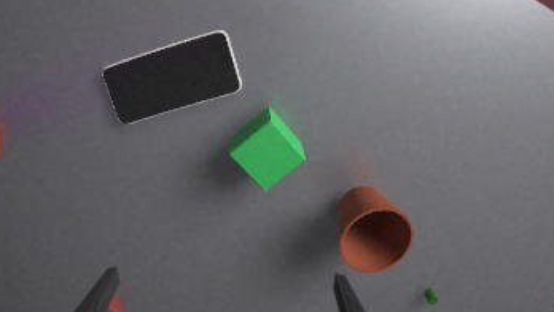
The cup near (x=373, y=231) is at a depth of 48 cm.
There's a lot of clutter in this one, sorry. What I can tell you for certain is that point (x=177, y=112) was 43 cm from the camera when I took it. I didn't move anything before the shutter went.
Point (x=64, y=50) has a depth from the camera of 39 cm.
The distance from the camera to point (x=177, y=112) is 43 cm.
